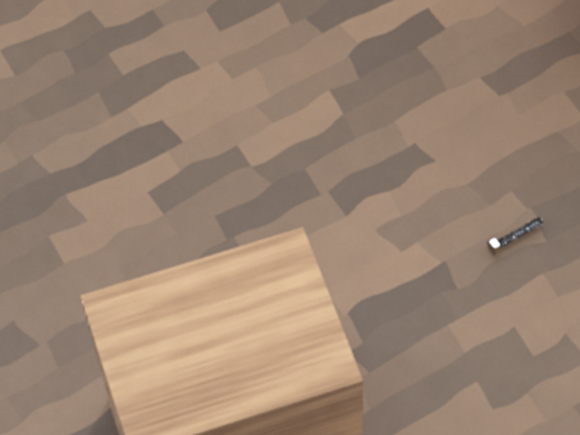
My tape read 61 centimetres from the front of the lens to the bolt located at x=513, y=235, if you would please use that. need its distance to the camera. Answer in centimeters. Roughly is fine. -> 61 centimetres.
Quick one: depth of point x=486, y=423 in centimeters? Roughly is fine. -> 58 centimetres.
